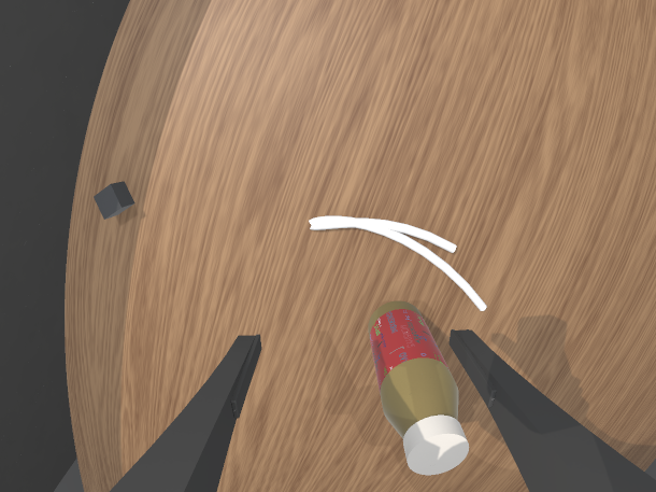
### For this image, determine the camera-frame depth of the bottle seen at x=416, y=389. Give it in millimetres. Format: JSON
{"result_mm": 166}

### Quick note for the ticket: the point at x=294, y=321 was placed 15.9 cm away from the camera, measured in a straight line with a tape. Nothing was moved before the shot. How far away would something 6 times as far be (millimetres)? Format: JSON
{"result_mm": 954}

